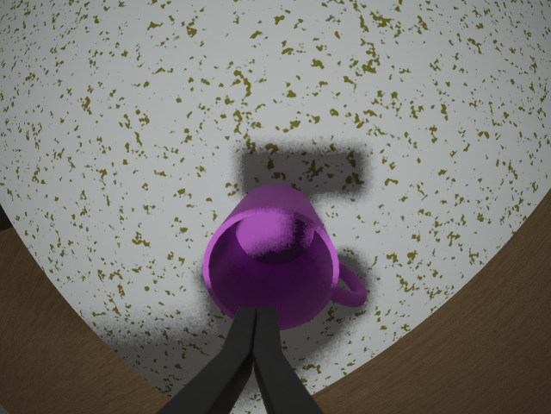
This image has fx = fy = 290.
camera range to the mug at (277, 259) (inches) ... 9.2
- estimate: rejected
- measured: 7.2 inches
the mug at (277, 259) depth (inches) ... 7.2
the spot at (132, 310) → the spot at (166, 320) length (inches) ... 1.2
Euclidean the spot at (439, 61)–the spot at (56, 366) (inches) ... 79.1
